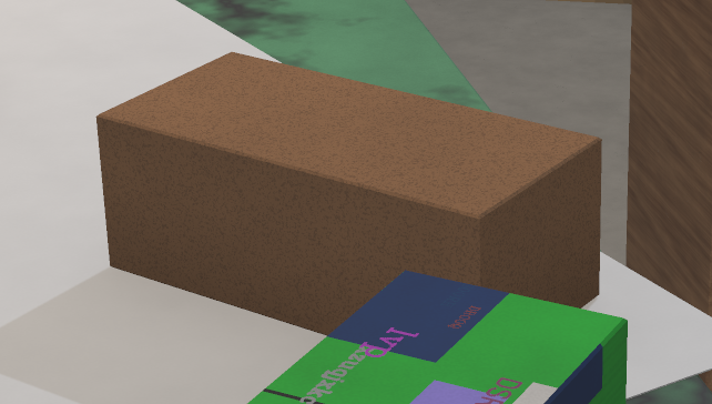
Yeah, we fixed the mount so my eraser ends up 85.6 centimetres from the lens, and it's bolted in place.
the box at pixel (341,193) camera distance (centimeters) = 63.8
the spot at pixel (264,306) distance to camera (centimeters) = 67.6
